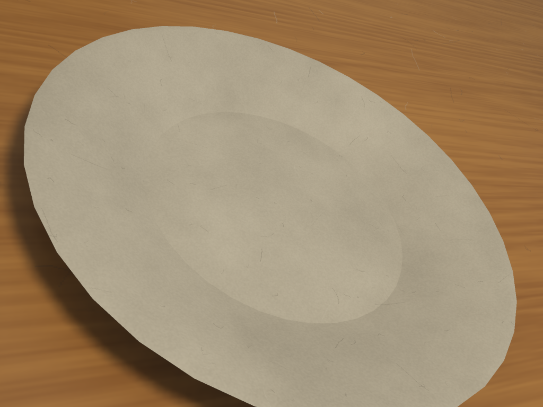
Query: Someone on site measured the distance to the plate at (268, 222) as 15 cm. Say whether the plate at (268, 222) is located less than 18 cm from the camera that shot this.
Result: Yes
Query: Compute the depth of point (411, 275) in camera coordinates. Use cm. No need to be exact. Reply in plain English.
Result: The depth is 16 cm.
